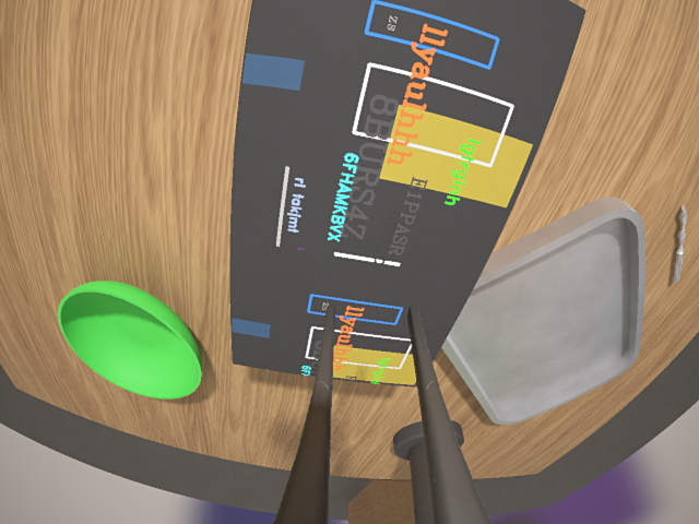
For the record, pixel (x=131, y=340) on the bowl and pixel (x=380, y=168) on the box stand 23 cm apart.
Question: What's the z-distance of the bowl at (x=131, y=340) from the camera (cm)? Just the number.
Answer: 23.6

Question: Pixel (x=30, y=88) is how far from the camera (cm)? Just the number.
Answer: 12.6

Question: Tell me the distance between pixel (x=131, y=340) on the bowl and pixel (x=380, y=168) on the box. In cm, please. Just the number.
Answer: 23

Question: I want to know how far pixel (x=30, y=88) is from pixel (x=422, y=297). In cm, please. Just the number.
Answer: 23.5

